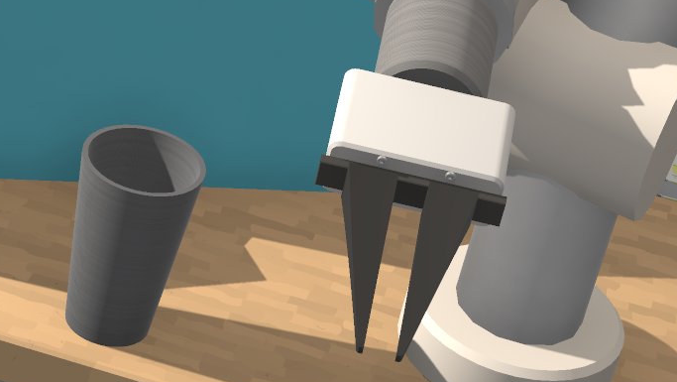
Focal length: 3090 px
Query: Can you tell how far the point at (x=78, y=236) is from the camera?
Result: About 5.4 feet from the camera.
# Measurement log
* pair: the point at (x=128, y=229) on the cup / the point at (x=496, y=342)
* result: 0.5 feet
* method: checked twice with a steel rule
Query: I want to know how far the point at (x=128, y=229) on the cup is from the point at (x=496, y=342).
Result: I get 0.5 feet.
